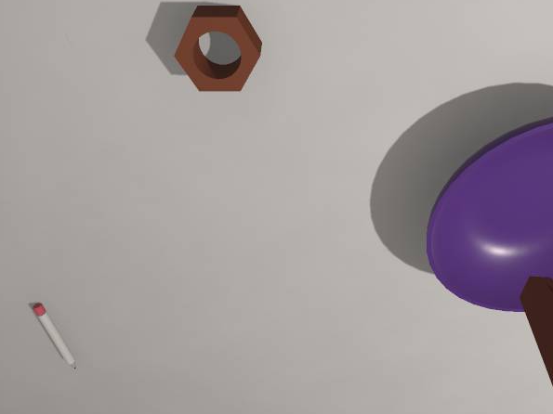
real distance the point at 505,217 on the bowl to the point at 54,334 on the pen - 0.37 metres
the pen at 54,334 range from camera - 0.41 metres
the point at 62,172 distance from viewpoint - 0.32 metres
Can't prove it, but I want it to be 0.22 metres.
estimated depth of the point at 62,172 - 0.32 metres
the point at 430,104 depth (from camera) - 0.29 metres
